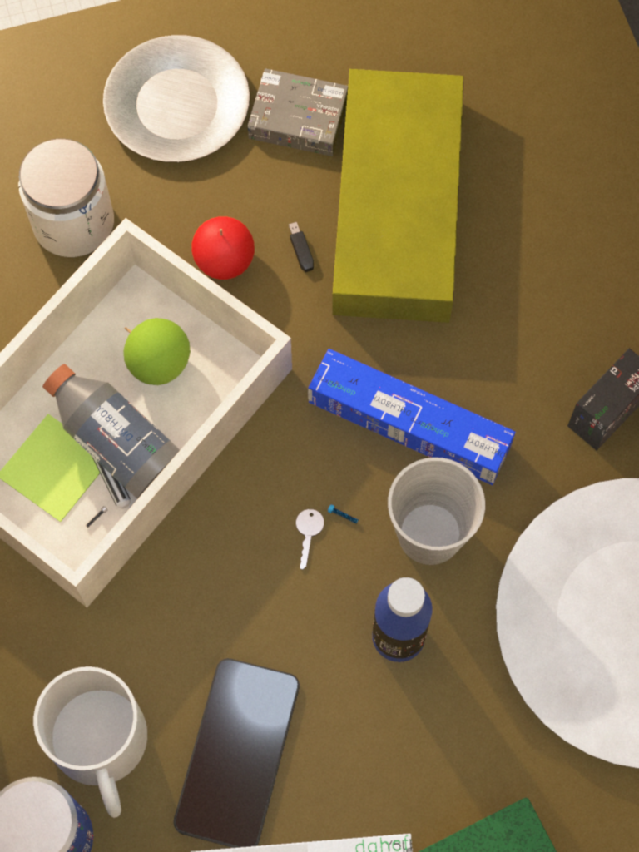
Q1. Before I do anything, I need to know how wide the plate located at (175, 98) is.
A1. 0.15 m

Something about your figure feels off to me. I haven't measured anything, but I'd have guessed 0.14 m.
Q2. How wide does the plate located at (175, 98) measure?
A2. 0.15 m

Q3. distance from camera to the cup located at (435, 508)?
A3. 1.53 m

